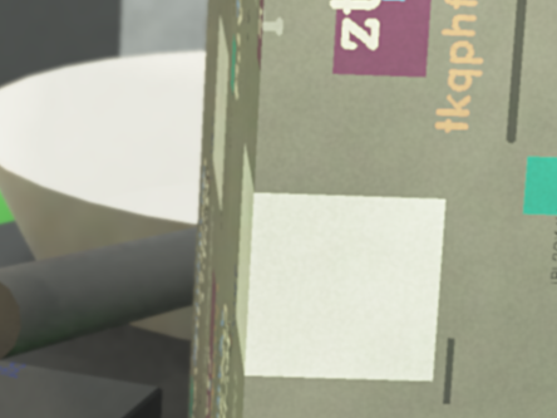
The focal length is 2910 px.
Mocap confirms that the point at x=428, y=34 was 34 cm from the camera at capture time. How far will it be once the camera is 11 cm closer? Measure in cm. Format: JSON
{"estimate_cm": 23}

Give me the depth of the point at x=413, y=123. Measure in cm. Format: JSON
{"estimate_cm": 34}

